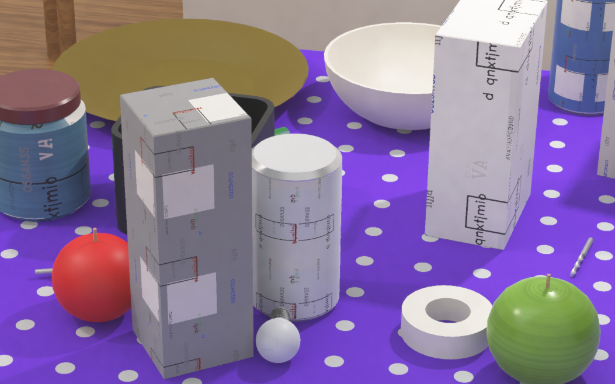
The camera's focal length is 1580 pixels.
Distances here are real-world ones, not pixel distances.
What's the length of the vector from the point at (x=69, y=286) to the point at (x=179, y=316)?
0.095 metres
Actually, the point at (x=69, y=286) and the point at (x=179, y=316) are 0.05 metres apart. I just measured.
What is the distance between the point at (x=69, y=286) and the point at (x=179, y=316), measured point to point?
0.05 metres
